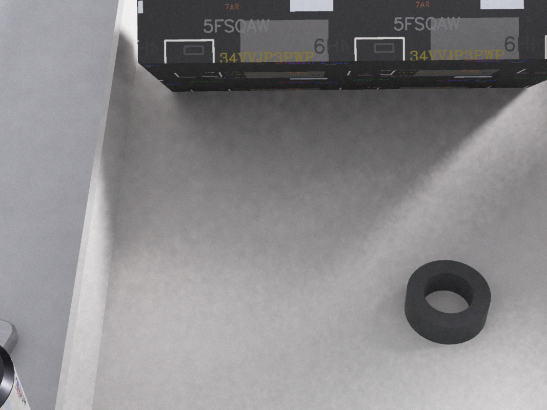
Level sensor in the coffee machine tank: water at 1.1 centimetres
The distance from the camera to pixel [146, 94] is 82.2 centimetres.
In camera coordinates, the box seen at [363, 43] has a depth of 63.5 centimetres.
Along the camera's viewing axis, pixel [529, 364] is 65.2 centimetres out.
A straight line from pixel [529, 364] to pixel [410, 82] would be 23.4 centimetres long.
